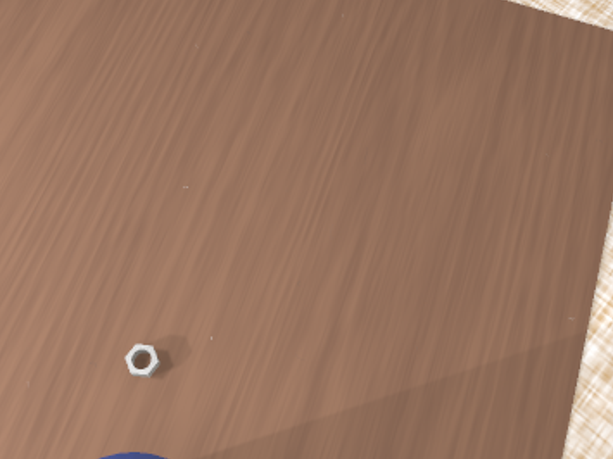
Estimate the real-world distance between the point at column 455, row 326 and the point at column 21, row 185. 22 centimeters
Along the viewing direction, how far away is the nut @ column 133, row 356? 31.5 centimeters
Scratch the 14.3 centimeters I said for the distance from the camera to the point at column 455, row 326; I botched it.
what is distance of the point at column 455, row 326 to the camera 33.2 centimeters
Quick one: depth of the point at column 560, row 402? 32.2 centimeters
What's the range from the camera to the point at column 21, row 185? 34.7 centimeters
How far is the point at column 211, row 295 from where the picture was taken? 33.2 centimeters
